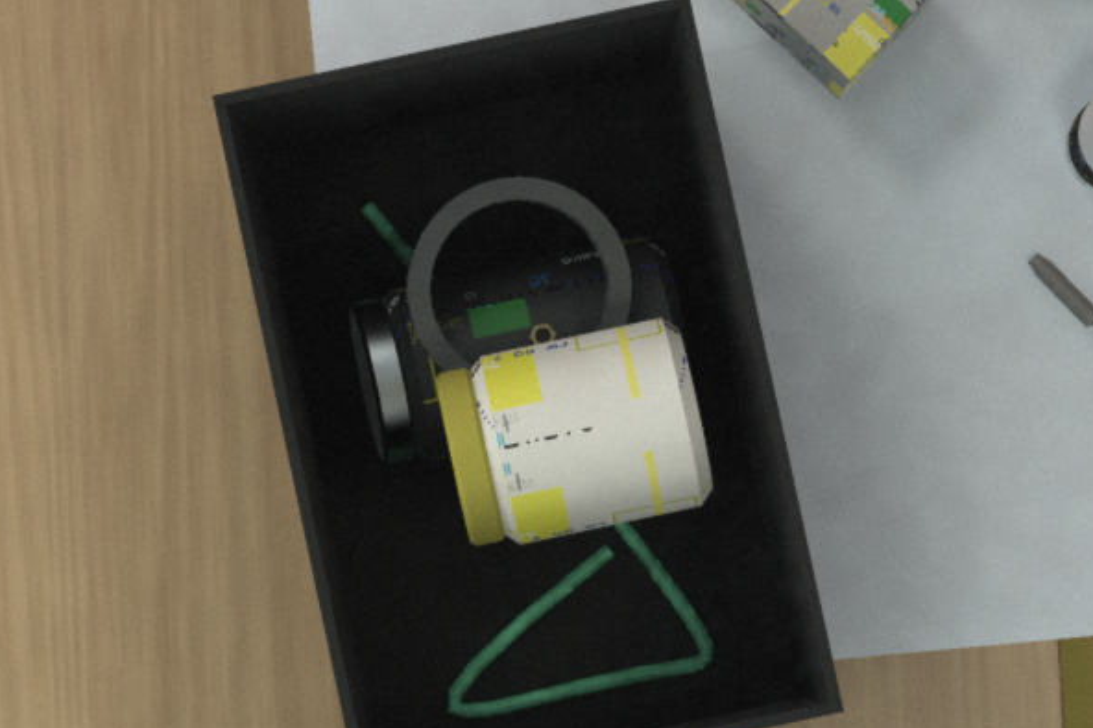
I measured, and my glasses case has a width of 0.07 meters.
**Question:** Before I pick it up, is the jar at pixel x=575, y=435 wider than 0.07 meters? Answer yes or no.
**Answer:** yes

